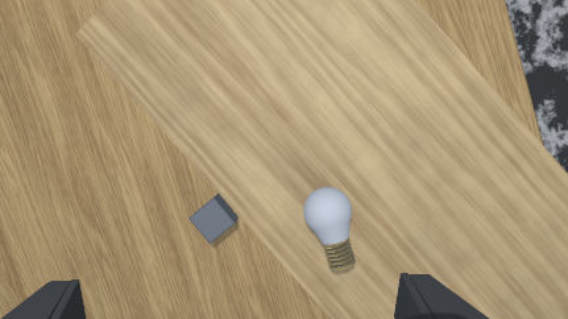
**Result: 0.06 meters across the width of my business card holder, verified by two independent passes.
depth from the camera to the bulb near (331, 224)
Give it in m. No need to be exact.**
Depth: 0.41 meters.

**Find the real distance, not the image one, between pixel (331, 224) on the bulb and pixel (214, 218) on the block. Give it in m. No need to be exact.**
approx 0.11 meters

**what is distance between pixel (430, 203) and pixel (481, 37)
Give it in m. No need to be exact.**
That's roughly 0.16 meters.

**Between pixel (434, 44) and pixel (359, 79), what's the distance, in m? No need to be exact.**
Somewhere around 0.08 meters.

